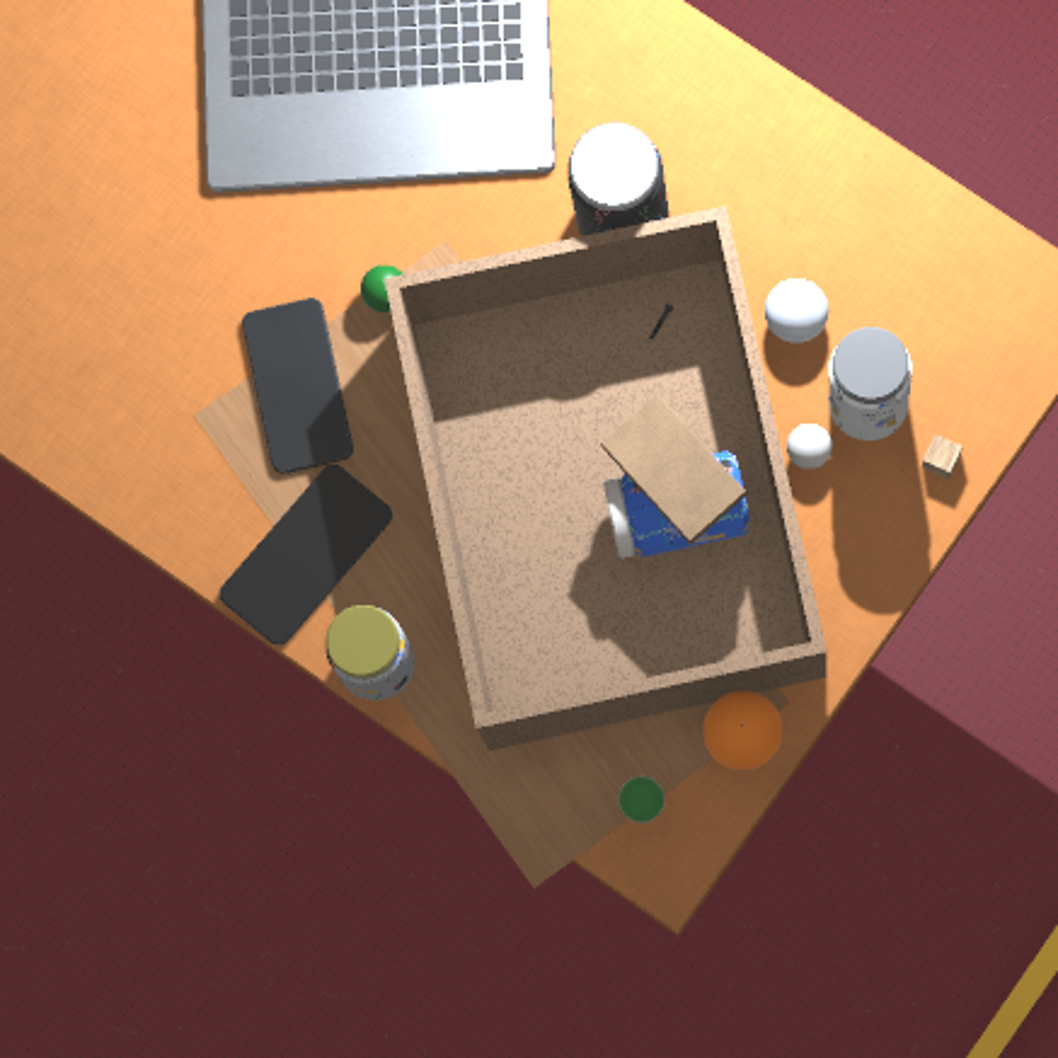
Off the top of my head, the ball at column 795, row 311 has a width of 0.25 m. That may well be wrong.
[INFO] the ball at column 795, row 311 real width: 0.05 m
